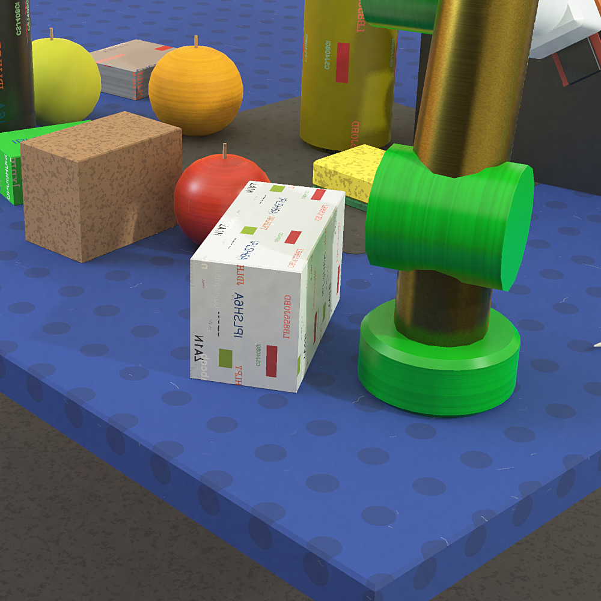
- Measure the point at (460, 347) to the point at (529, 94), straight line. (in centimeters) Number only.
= 37.4
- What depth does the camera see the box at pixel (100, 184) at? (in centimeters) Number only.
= 85.1
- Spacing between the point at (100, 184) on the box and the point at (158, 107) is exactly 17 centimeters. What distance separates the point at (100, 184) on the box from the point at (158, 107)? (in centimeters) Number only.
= 17
